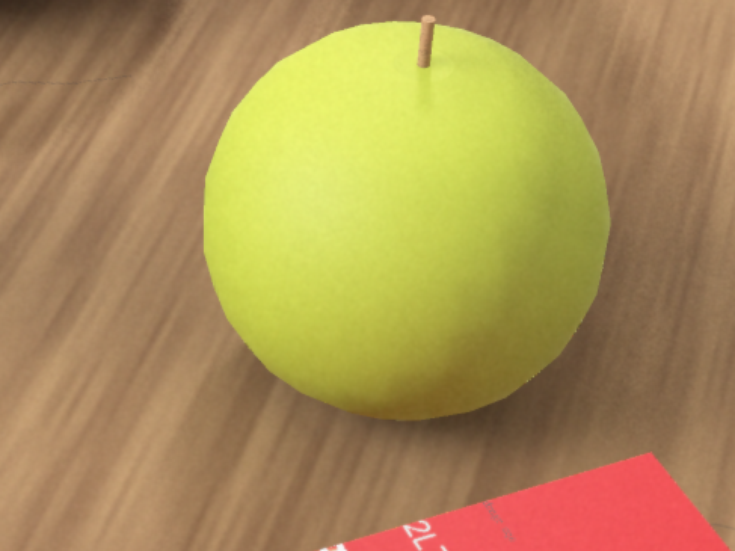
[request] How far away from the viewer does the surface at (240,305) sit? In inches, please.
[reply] 17.4 in
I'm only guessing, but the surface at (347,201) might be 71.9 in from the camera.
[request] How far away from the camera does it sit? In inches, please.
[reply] 16.6 in
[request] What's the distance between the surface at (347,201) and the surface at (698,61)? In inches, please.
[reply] 7.4 in
